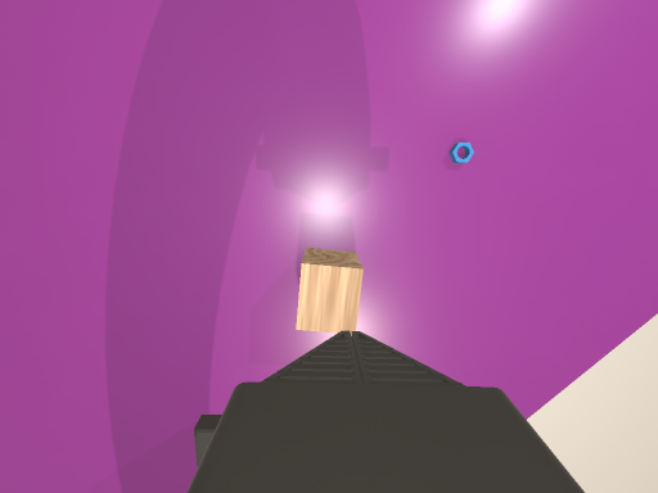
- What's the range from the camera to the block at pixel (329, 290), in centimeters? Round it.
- approx. 18cm
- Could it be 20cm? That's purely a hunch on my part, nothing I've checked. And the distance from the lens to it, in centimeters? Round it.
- approx. 18cm
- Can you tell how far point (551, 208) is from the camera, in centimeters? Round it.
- approx. 22cm
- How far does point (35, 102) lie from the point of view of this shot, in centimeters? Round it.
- approx. 21cm
